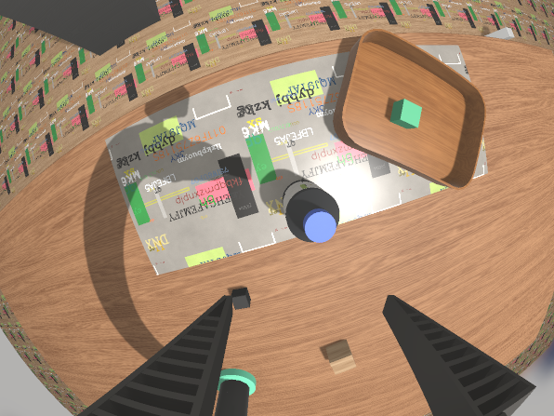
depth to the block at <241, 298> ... 35.6 cm
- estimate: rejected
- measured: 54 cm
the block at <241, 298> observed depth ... 54 cm
